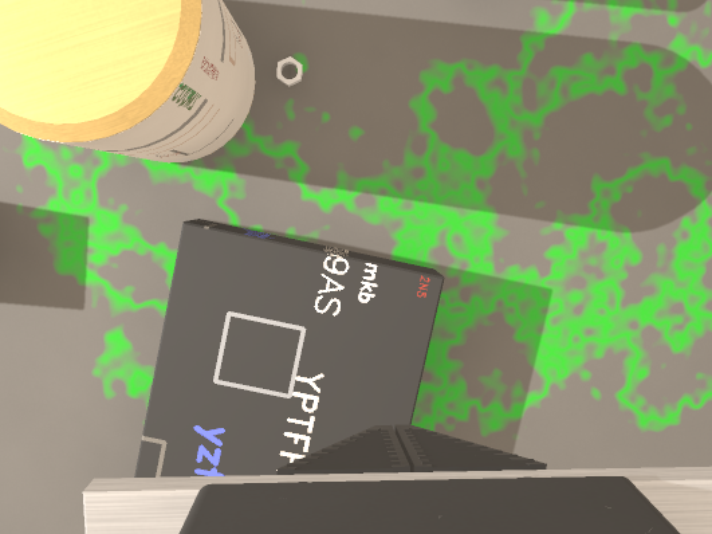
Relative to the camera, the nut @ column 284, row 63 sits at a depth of 29.3 cm.
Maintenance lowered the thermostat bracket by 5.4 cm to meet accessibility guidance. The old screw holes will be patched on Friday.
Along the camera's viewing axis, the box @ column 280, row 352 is 27.5 cm out.
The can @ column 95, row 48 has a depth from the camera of 17.6 cm.
